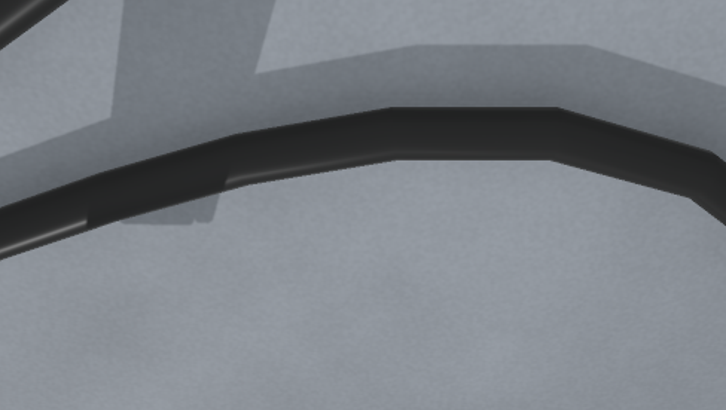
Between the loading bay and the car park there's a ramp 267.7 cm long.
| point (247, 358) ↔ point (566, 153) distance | 5.7 cm. |
